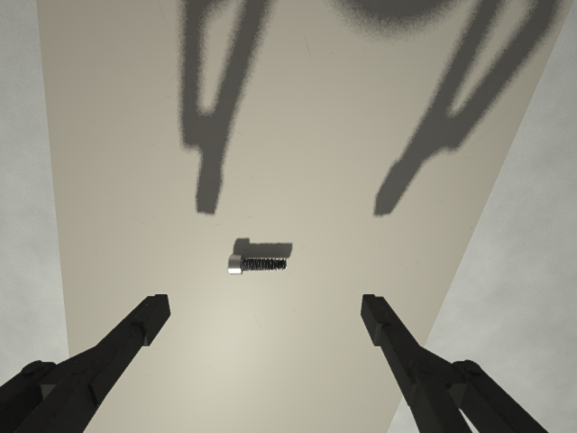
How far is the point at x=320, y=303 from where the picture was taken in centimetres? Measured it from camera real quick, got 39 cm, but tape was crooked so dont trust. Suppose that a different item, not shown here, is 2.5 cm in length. 15.5 cm
